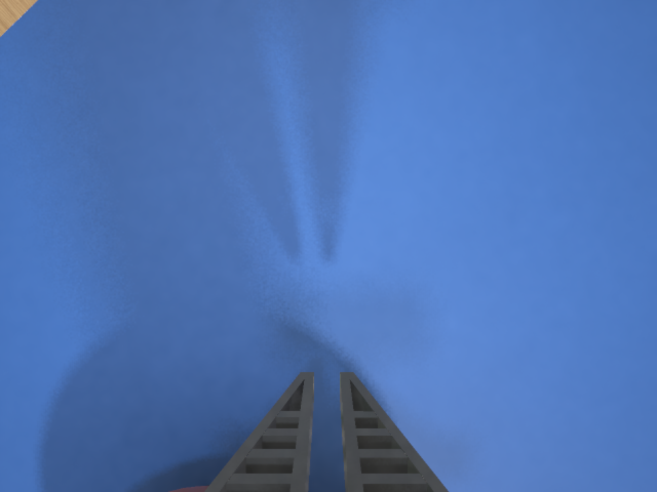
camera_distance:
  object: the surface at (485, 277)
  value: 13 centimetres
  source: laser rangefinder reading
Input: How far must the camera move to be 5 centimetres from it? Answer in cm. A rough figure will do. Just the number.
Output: 8
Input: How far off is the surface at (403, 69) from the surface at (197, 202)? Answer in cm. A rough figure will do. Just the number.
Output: 8
